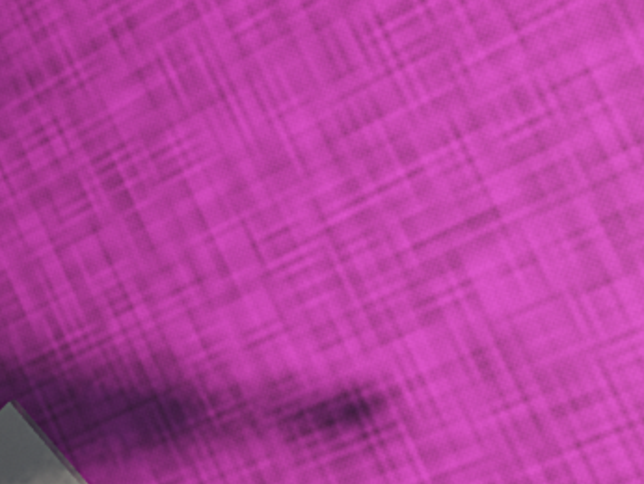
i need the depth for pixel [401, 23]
237 millimetres
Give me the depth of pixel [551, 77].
223 millimetres
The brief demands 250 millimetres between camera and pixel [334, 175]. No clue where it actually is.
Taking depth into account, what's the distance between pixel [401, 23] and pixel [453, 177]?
62 millimetres
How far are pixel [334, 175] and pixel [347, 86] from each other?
35 millimetres
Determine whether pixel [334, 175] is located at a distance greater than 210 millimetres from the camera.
yes
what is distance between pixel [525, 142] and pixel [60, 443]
239 millimetres
